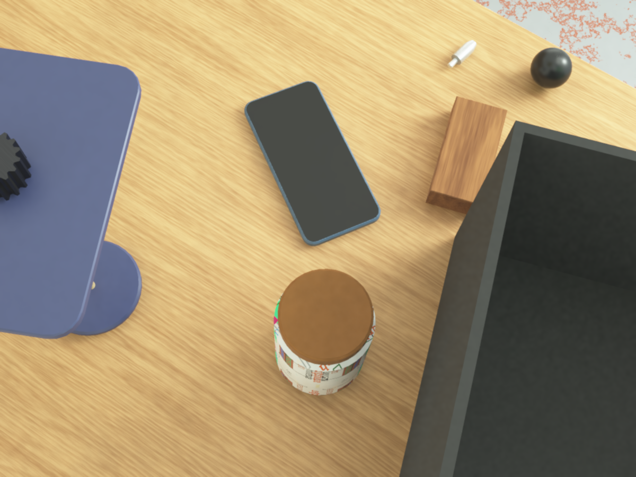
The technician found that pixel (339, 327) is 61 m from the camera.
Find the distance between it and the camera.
About 60.6 centimeters, going by the photo. Is 61 m a typo?
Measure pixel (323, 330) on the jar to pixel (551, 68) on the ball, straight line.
about 37.2 centimeters
